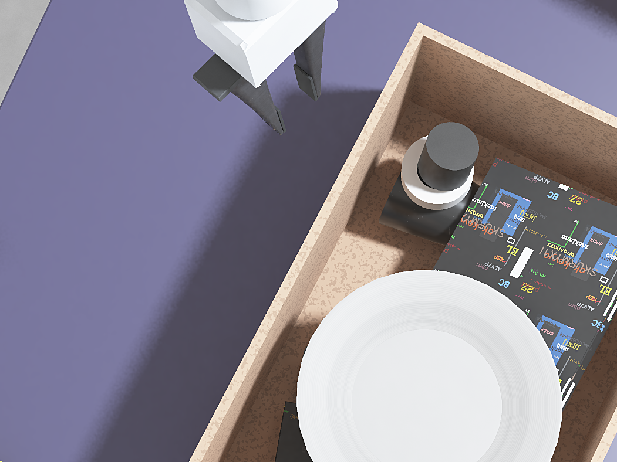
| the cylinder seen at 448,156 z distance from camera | 1.58 meters |
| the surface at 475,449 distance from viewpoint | 1.55 meters |
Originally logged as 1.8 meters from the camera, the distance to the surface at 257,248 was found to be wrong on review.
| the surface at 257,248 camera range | 1.7 meters |
